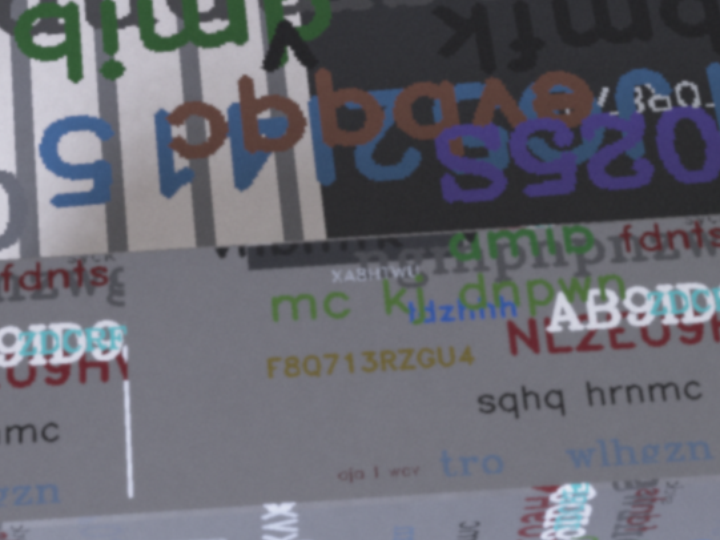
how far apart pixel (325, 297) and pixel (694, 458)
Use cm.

6.3

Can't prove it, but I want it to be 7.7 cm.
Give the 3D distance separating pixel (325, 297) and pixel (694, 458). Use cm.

6.3

